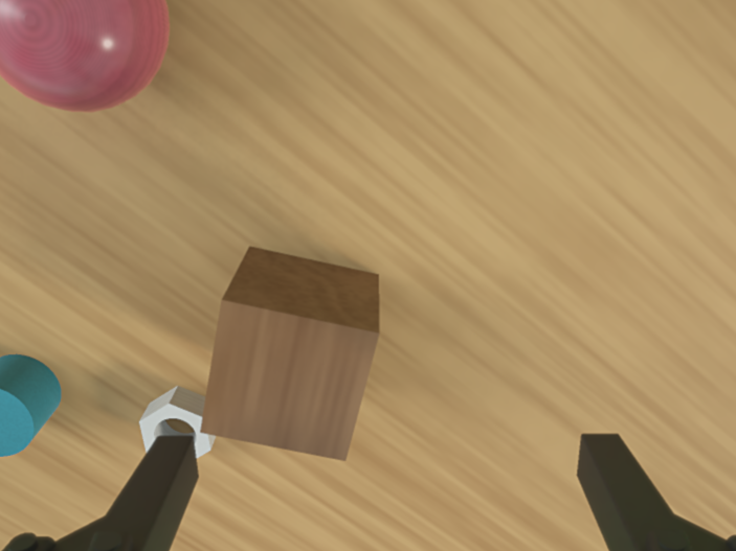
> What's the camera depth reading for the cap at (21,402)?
Estimated at 18.6 cm.
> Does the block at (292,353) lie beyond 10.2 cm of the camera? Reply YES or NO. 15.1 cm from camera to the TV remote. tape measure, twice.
YES
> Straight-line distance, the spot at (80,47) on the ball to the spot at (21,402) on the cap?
About 10.3 cm.
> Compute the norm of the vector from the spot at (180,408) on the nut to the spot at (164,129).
Straight line: 7.9 cm.
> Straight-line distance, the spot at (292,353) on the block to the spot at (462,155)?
Roughly 6.8 cm in a straight line.
